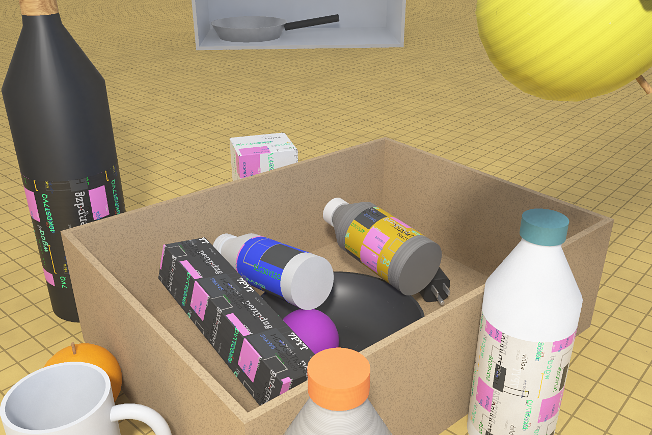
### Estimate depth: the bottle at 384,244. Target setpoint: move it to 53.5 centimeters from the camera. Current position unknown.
59 centimeters

